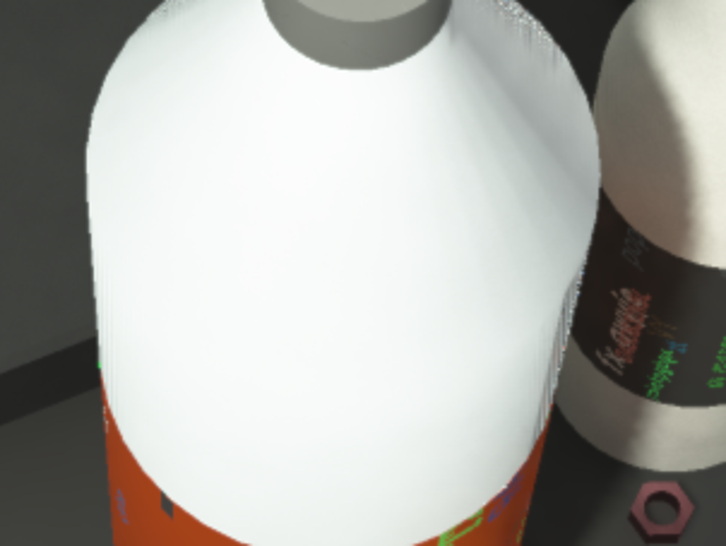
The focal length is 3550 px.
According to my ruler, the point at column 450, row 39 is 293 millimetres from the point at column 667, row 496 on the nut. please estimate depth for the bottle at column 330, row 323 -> 580 millimetres.
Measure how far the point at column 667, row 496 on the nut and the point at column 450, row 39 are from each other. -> 293 millimetres.
